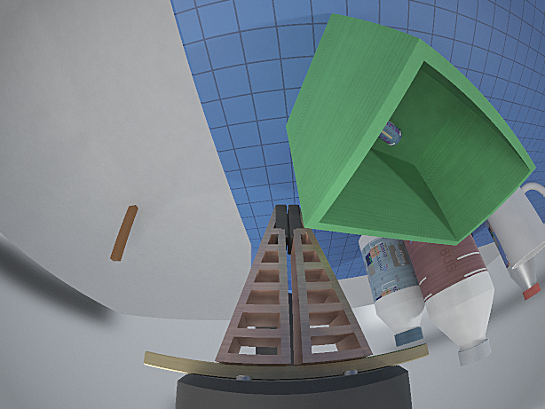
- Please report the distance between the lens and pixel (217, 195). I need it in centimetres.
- 152.1cm
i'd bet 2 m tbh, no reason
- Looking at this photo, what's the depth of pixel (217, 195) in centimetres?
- 152.1cm
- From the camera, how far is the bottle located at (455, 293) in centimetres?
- 13.1cm
